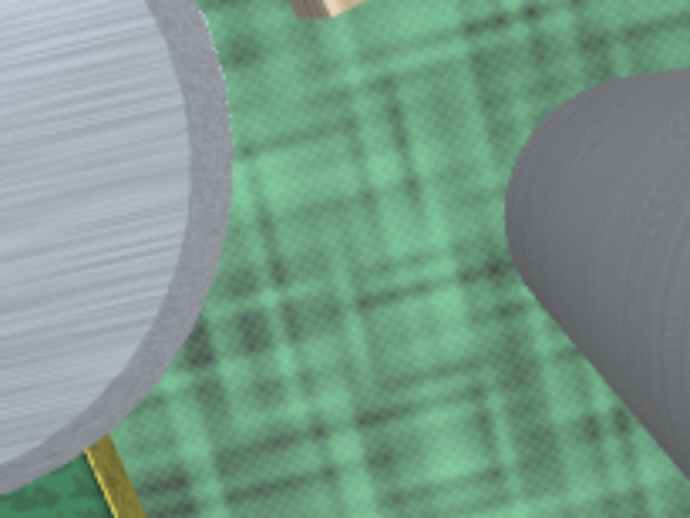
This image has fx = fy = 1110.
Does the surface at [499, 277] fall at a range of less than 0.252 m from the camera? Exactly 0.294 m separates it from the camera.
No.
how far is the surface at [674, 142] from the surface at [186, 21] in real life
It comes to 0.109 m.
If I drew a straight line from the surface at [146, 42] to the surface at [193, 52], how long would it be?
I get 0.006 m.
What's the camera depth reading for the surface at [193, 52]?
The camera is 0.119 m from the surface at [193, 52].
